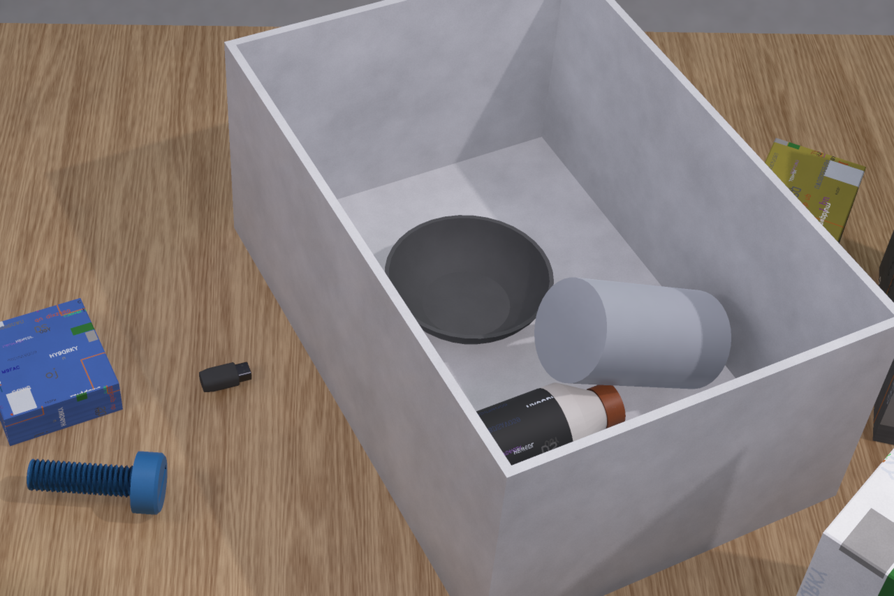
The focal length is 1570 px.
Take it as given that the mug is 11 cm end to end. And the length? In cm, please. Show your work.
Physical size ≈ 11.0 cm (given)
There's nothing to calculate: the length is 11.0 cm.
